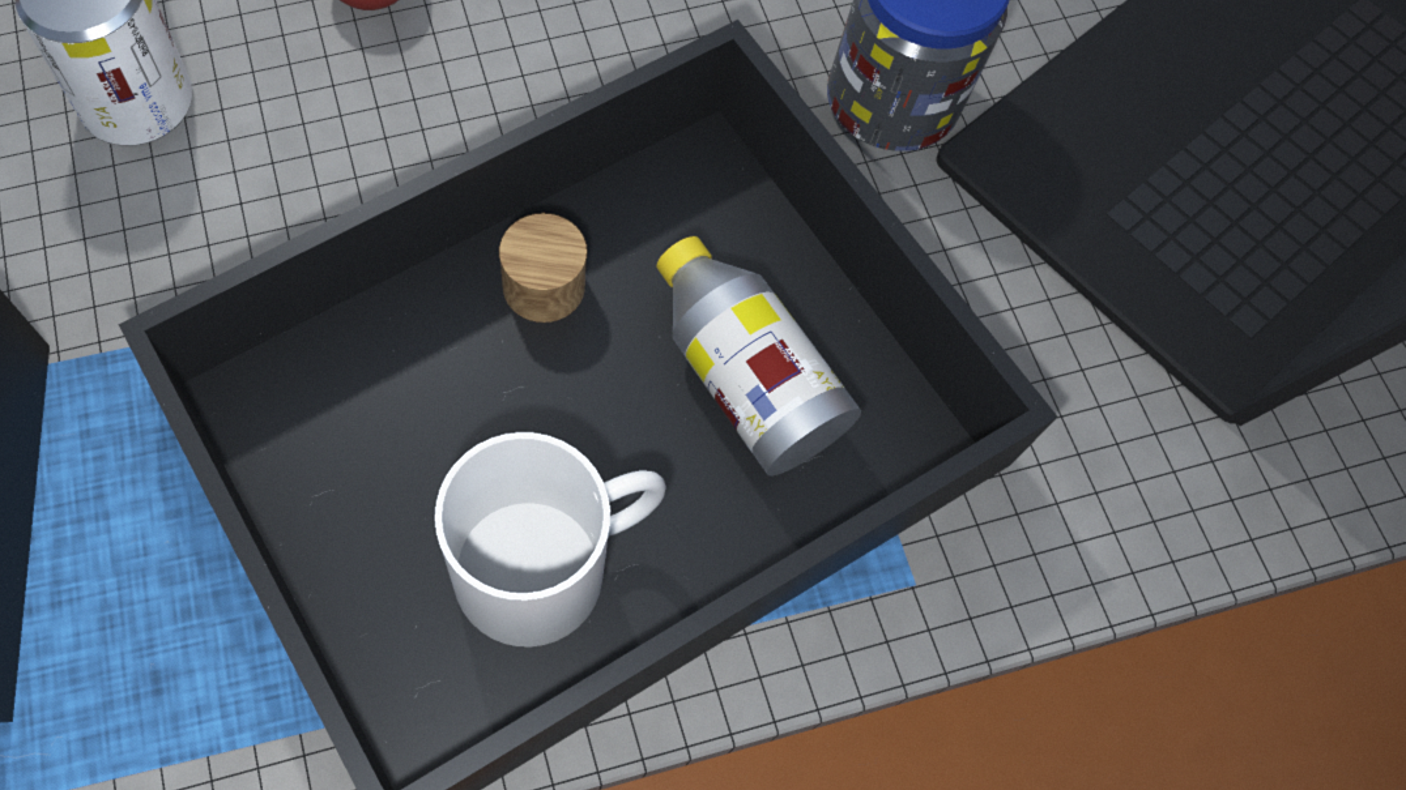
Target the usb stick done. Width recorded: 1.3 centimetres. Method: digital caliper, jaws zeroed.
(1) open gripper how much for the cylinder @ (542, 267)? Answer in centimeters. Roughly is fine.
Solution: 5 centimetres
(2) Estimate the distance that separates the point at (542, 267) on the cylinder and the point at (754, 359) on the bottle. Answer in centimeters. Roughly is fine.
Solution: 13 centimetres
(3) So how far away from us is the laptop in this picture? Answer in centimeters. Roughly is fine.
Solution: 80 centimetres
